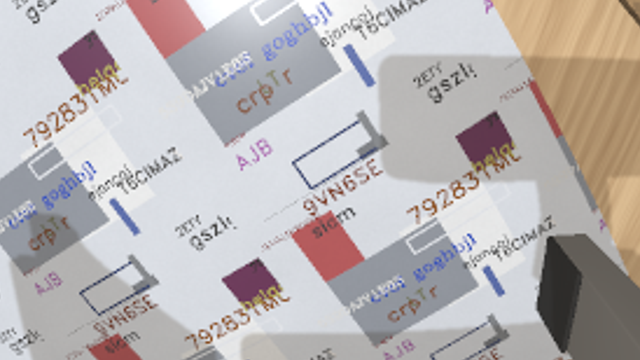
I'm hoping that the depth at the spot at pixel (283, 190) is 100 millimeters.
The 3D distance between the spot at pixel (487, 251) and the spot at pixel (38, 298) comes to 105 millimeters.
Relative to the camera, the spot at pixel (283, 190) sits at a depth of 129 millimeters.
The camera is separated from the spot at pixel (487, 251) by 137 millimeters.
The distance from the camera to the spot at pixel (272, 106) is 123 millimeters.
